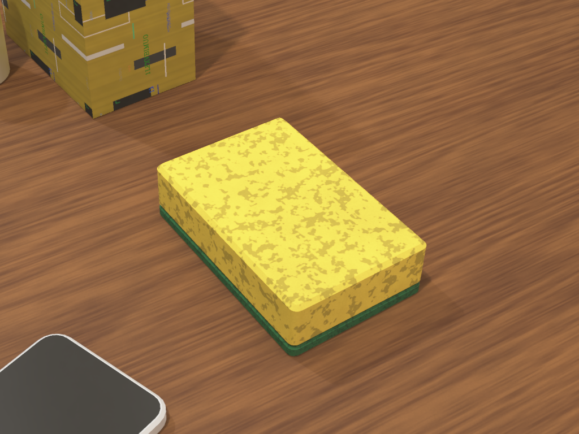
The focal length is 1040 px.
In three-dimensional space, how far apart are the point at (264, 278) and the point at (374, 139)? about 15.3 centimeters
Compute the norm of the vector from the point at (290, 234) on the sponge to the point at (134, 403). about 10.1 centimeters
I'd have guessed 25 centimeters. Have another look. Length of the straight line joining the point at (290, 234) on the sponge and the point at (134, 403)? about 10.1 centimeters
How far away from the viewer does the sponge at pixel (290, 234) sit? about 45.7 centimeters
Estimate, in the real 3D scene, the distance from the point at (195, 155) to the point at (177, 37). about 10.3 centimeters
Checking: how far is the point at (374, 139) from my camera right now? about 56.2 centimeters
